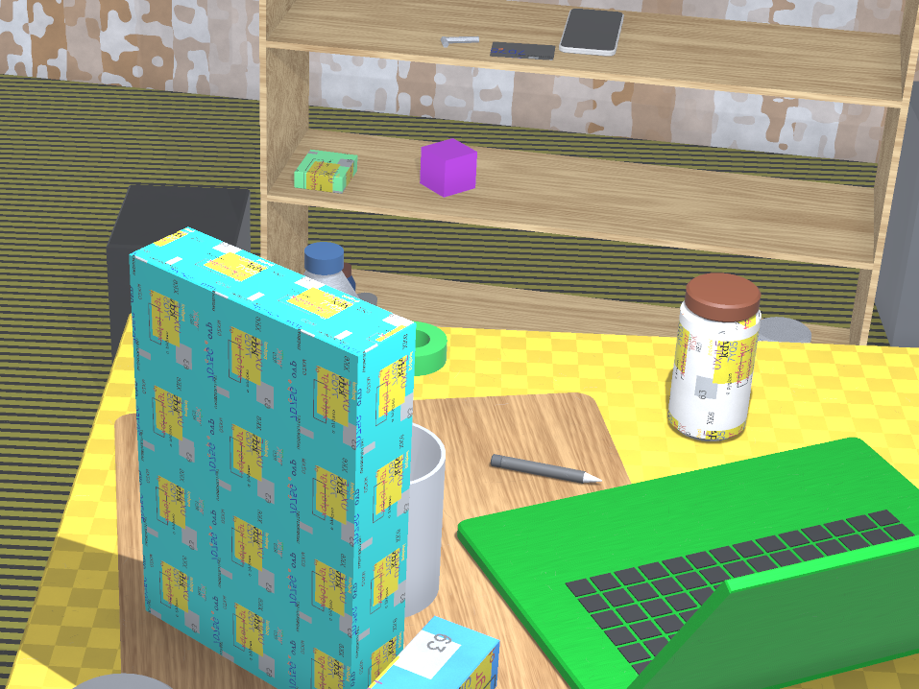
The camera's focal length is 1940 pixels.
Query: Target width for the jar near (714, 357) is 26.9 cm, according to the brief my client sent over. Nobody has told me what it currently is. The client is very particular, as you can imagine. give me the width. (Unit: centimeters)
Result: 6 cm
